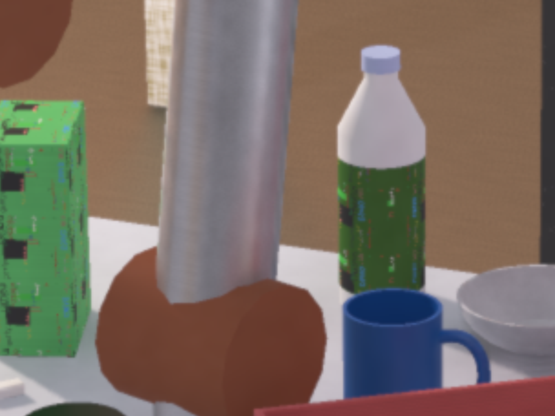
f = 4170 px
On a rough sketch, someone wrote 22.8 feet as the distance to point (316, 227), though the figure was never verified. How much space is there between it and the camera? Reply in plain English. The camera is separated from point (316, 227) by 16.6 feet.
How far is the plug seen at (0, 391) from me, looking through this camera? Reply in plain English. The camera sees the plug seen at (0, 391) at a depth of 10.1 feet.
